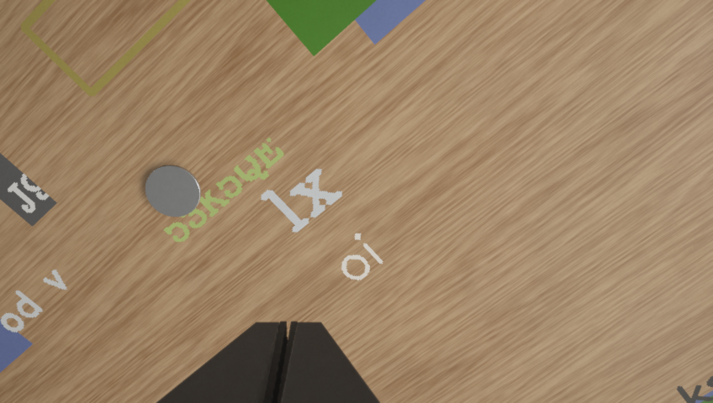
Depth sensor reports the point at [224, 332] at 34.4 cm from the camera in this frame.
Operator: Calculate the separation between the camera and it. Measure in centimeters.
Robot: 34.4 cm
